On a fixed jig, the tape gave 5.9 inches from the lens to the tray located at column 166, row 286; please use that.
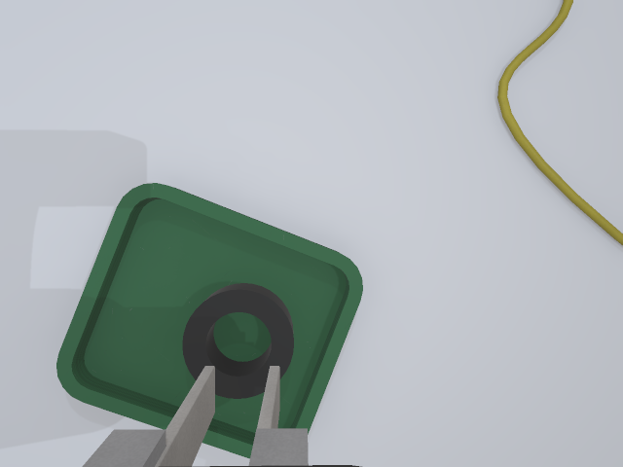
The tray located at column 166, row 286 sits 5.9 inches from the camera.
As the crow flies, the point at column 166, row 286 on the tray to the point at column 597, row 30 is 8.8 inches.
